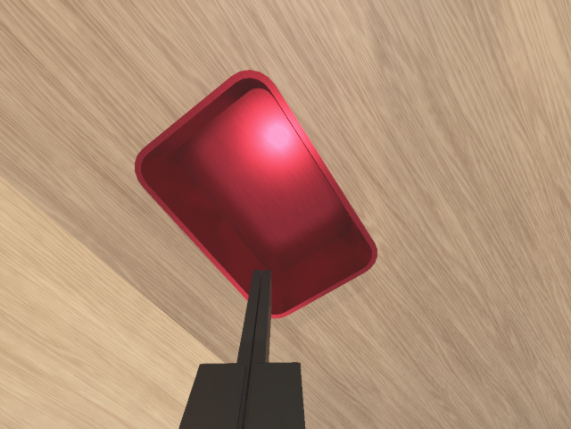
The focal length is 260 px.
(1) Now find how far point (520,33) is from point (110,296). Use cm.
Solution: 139.5 cm
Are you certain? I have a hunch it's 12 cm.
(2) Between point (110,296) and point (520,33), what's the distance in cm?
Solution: 139.5 cm
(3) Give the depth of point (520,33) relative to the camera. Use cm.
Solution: 24.4 cm
